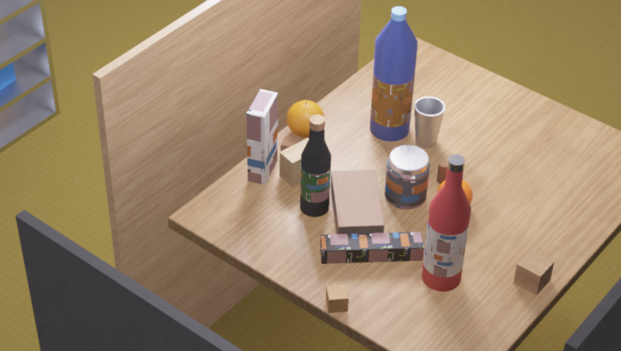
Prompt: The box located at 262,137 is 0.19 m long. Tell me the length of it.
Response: 0.19 m.

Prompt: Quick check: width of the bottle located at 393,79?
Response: 0.08 m.

